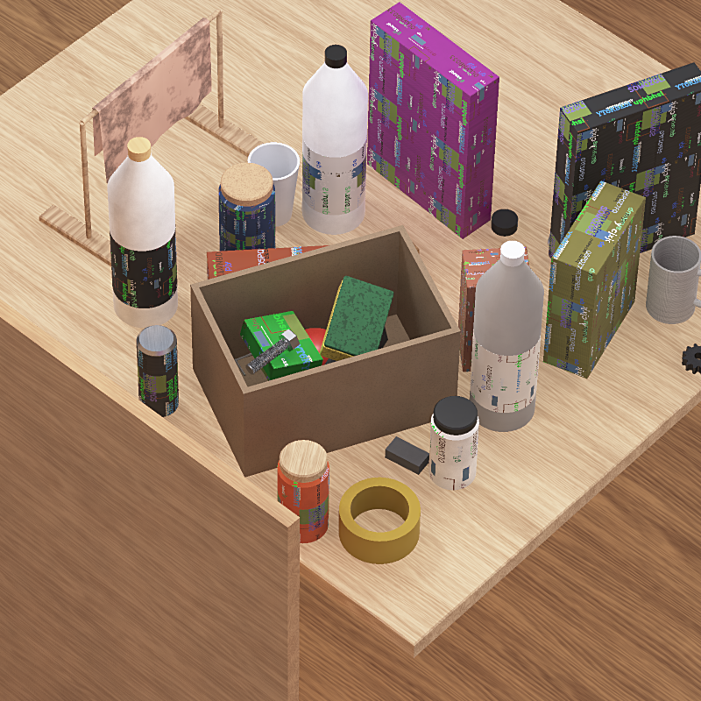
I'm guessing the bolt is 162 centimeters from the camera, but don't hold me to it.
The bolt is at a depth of 489 centimeters.
